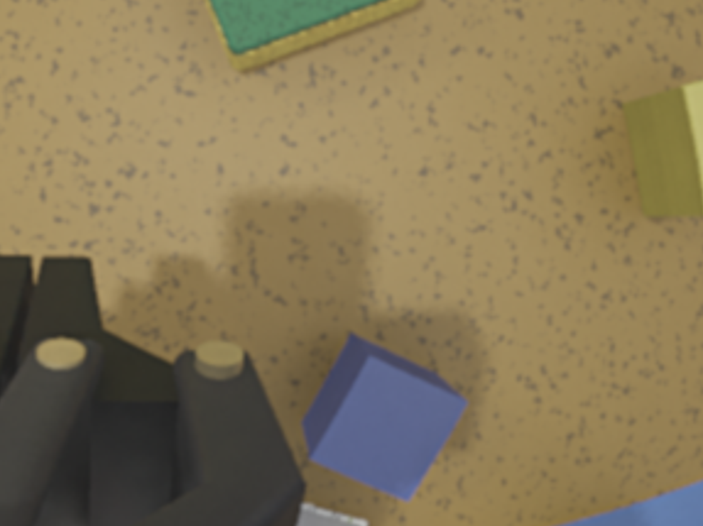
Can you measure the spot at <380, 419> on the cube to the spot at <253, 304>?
They're about 6 centimeters apart.

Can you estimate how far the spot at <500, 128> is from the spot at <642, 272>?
The distance is about 8.1 centimeters.

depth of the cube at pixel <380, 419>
Looks like 20.4 centimeters.

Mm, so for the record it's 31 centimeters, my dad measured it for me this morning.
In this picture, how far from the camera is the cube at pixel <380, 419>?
The camera is 31 centimeters from the cube at pixel <380, 419>.

